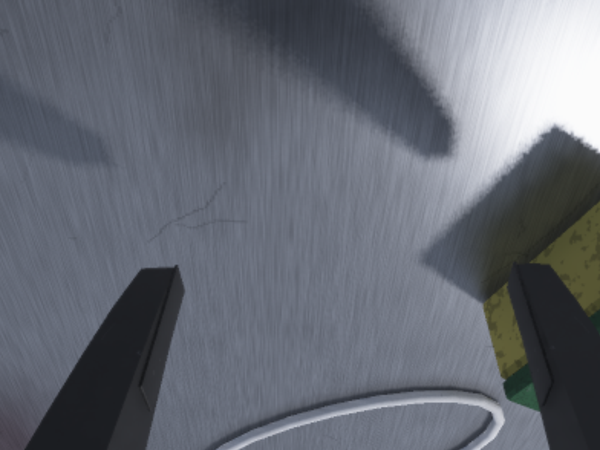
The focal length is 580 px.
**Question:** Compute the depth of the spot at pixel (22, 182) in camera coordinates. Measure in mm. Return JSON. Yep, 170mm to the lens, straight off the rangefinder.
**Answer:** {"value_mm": 170}

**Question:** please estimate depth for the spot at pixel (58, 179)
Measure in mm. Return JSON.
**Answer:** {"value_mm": 169}

